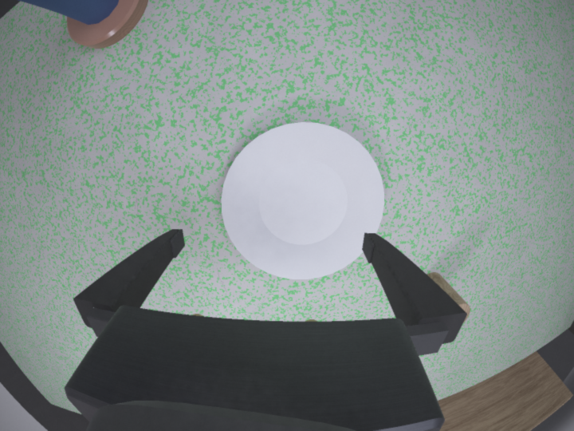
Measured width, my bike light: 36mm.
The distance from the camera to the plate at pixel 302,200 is 238mm.
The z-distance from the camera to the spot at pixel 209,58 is 195mm.
